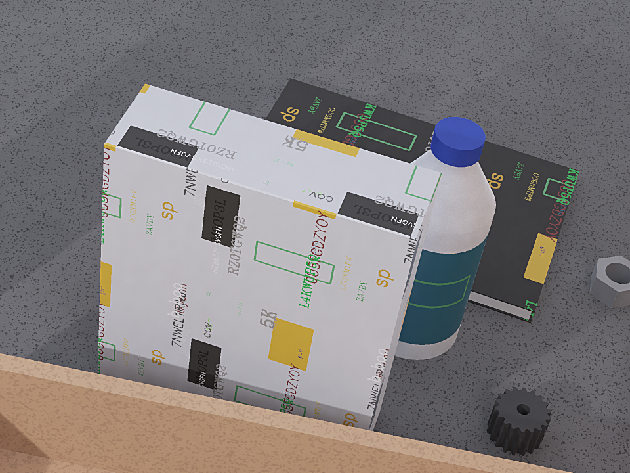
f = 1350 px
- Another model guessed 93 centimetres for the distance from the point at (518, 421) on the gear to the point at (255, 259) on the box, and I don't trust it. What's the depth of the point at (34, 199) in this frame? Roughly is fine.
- 94 centimetres.
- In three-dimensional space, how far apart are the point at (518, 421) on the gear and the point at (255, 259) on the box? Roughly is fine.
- 22 centimetres.
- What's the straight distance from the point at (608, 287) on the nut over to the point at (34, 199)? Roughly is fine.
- 40 centimetres.
